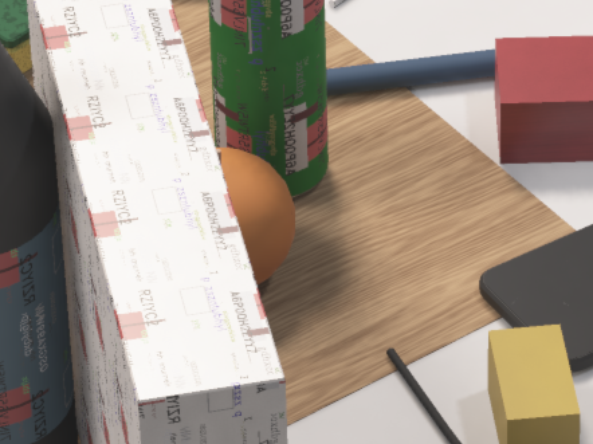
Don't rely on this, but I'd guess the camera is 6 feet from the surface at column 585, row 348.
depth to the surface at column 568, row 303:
6.2 feet
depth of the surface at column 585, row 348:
6.1 feet
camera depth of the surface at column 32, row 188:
5.5 feet
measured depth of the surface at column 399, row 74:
6.6 feet
